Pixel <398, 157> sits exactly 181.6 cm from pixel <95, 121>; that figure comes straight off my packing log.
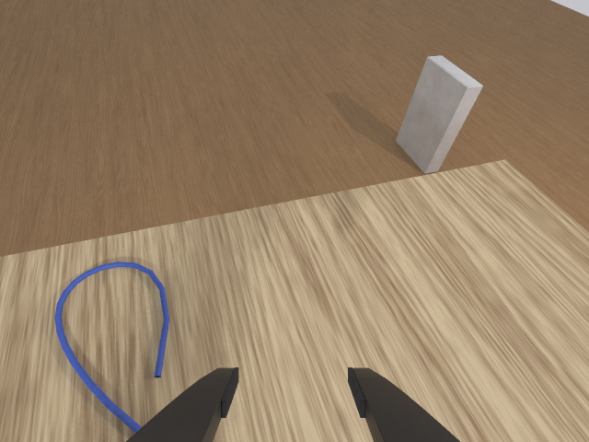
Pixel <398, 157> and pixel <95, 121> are 181.6 cm apart.
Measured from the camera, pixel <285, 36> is 309 cm away.
